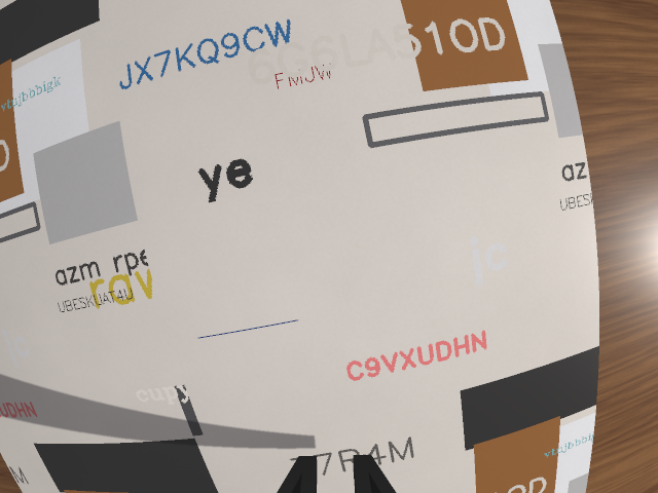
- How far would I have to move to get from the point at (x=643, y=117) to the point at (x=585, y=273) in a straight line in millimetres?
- About 52 millimeters
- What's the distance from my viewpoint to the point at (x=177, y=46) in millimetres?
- About 90 millimeters
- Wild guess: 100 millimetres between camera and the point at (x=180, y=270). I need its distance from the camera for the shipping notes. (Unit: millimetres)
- About 98 millimeters
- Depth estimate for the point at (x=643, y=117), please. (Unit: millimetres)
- About 94 millimeters
